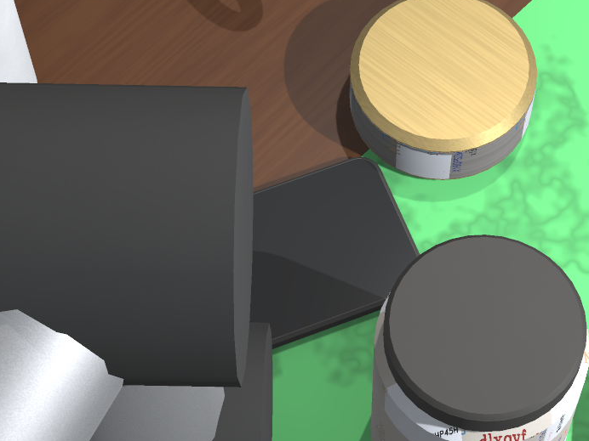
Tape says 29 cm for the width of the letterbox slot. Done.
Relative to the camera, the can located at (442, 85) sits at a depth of 82.1 cm.
